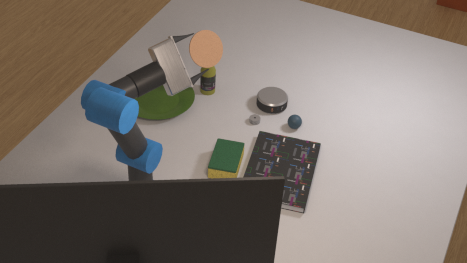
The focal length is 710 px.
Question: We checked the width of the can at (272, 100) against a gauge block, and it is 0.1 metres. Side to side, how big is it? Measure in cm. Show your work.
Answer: True size = 10.0 cm (your figure)
There's nothing to calculate: the width is 10.0 cm.
